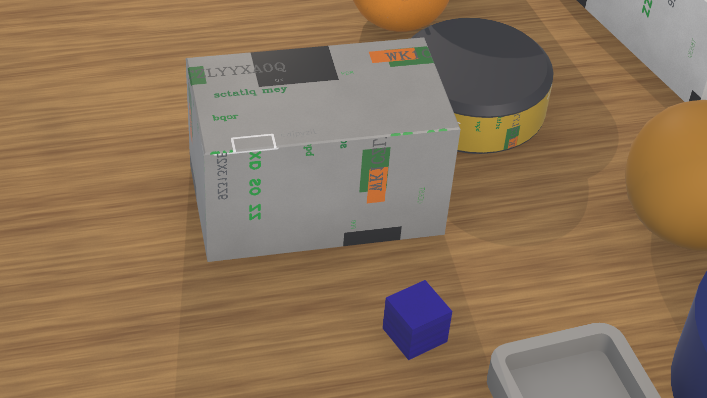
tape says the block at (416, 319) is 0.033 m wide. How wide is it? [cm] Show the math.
Actual size ≈ 3.3 cm (your figure)
Answer: 3.3 cm
